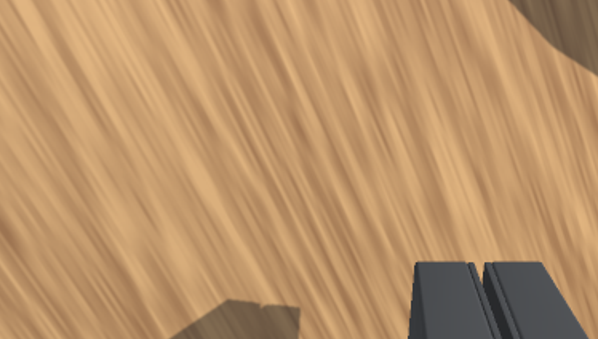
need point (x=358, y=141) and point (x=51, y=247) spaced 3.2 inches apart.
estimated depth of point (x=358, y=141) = 5 inches
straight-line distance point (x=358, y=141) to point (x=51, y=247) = 1.4 inches
